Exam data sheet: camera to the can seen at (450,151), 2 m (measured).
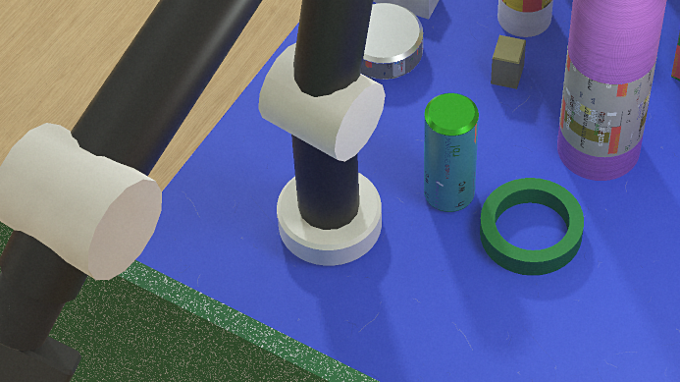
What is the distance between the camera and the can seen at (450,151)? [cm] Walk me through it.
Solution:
Depth = 200.0 cm, as given
No estimate is needed, so the answer is 200.0 cm.
